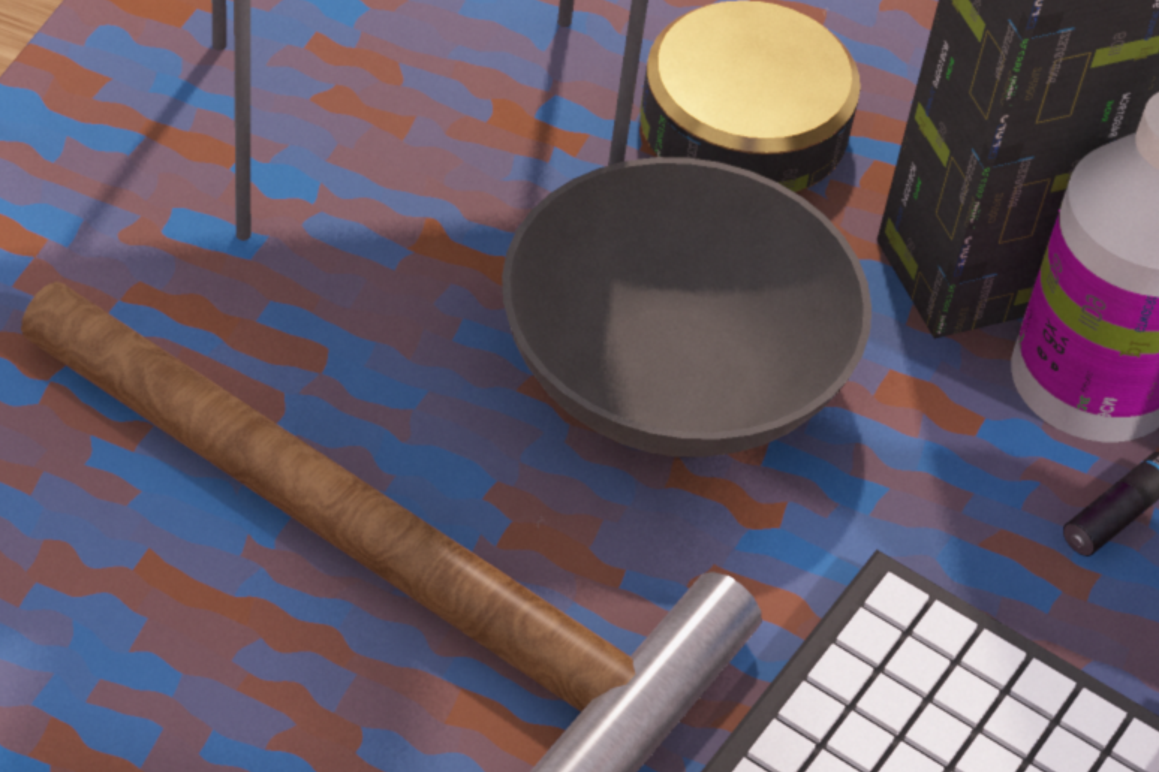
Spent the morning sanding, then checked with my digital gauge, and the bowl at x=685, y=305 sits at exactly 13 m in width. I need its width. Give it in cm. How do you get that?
13 m can't be right, so I'll go by the picture.
Depth ≈ 101.6 cm
Opposite edges: (505, 307), (870, 307)
Apparent span = 870 − 505 = 365 px
Focal length ≈ 2770 px
Real span = depth × apparent span / focal length = 101.6 × 365 / 2770 = 13.4 cm
